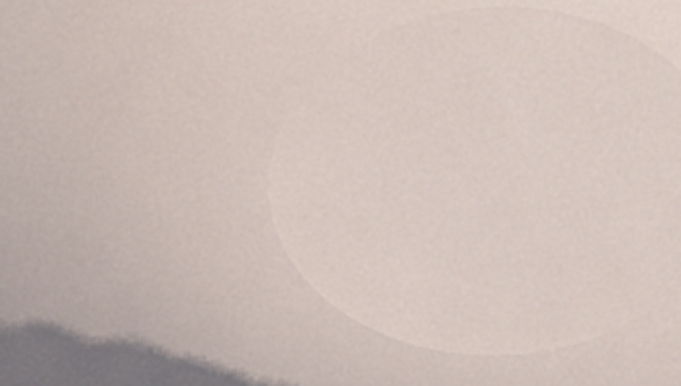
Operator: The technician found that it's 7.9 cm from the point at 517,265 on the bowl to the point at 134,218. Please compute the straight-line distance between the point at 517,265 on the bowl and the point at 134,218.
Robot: 7.9 cm
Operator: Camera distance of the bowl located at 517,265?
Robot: ~26.8 cm
